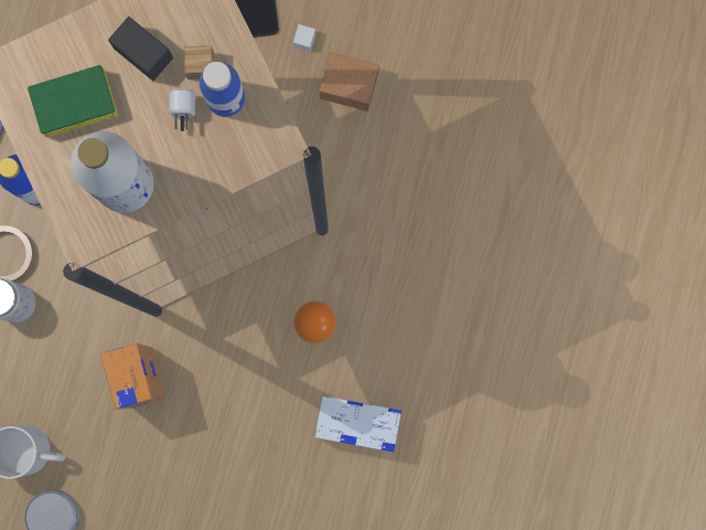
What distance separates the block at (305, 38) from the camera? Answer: 7.3 feet.
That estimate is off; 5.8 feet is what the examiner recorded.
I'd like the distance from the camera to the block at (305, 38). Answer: 5.8 feet.
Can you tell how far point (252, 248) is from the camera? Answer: 5.8 feet.
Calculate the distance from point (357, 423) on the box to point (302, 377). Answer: 0.4 feet.
